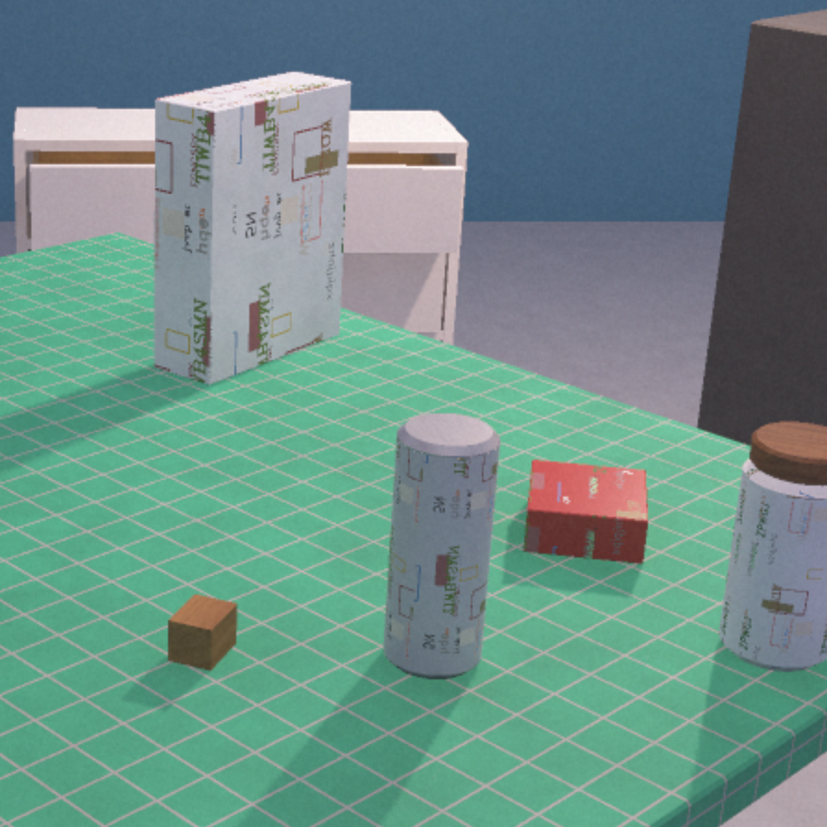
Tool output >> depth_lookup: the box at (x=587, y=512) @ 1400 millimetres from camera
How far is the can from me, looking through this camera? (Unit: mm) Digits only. 1177
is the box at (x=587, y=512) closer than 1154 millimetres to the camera no
